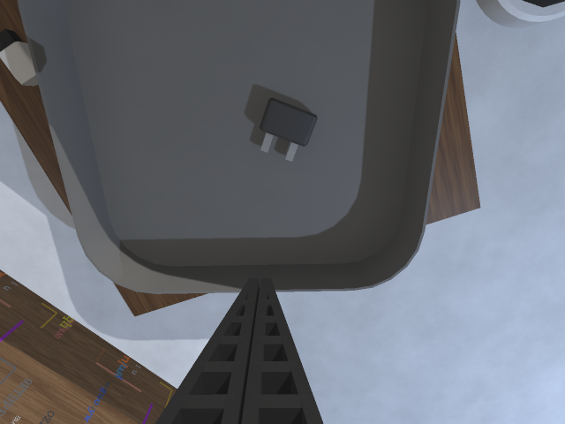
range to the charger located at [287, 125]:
24.3 centimetres
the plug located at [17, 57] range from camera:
22.6 centimetres
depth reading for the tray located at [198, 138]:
26 centimetres
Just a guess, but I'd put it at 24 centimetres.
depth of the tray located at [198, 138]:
26 centimetres
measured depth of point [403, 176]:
27.3 centimetres
